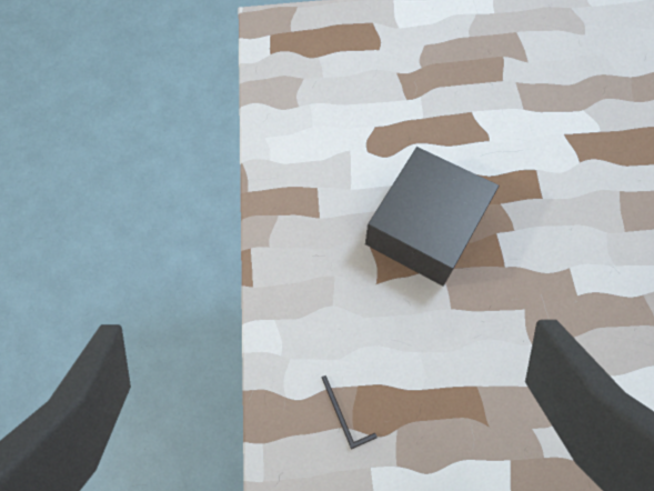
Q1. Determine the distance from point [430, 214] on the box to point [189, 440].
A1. 39.8 inches

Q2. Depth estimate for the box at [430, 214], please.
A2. 19.8 inches

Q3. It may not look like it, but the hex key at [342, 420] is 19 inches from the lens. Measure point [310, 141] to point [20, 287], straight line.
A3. 46.5 inches

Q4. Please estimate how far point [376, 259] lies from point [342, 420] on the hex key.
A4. 6.1 inches

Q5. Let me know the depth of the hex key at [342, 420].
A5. 19 inches

